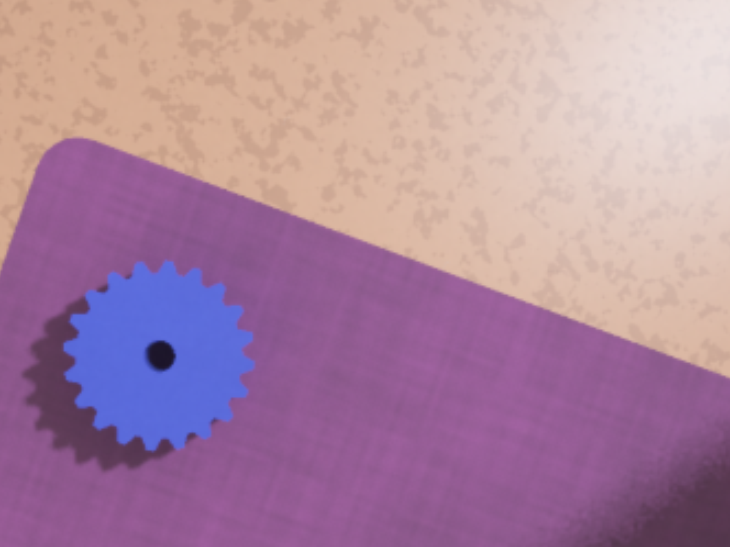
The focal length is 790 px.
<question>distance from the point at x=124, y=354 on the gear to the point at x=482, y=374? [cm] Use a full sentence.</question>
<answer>The point at x=124, y=354 on the gear and the point at x=482, y=374 are 11.2 cm apart.</answer>
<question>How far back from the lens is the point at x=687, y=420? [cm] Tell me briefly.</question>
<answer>The point at x=687, y=420 is at a depth of 26.8 cm.</answer>
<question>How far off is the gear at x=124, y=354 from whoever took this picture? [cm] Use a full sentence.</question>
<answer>The distance from the camera to the gear at x=124, y=354 is 21.5 cm.</answer>
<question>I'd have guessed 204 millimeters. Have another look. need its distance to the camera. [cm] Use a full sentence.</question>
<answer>In camera coordinates, the gear at x=124, y=354 has a depth of 21.5 cm.</answer>
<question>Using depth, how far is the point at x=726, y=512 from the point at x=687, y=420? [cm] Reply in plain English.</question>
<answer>Straight-line distance, the point at x=726, y=512 to the point at x=687, y=420: 3.3 cm.</answer>
